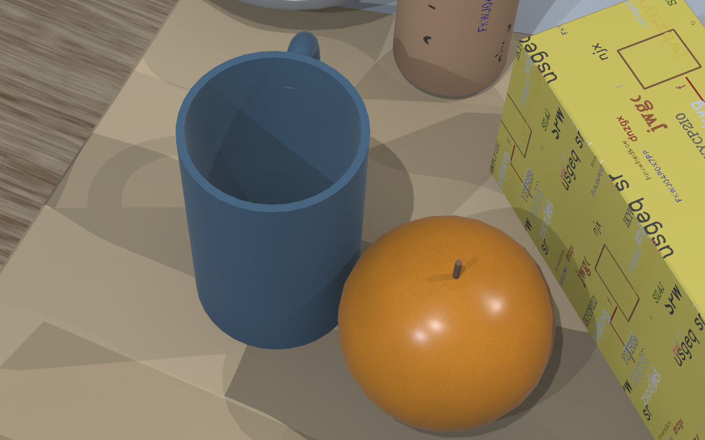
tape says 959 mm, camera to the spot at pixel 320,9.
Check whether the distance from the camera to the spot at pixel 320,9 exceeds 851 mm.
yep
